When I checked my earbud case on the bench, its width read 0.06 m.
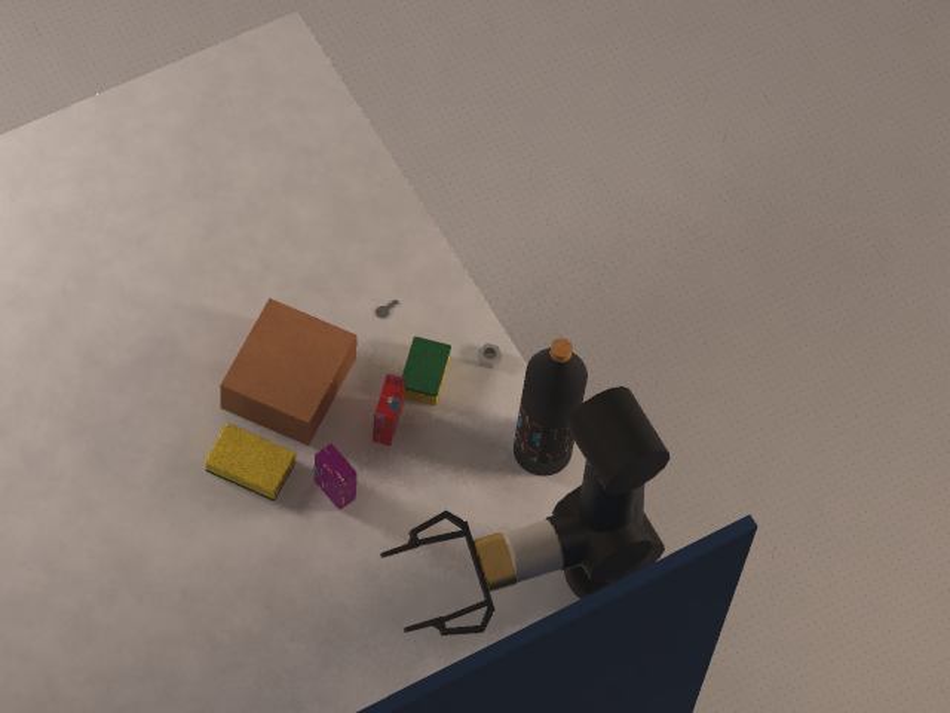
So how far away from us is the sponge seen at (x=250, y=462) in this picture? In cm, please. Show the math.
True span ≈ 7.9 cm
Endpoints: (240, 484), (261, 437)
Span in the image = √((261 − 240)² + (484 − 437)²) = 51 px
Focal length ≈ 2840 px
Depth = focal length × true span ÷ span in the image = 2840 × 7.9 ÷ 51 = 439.9 cm
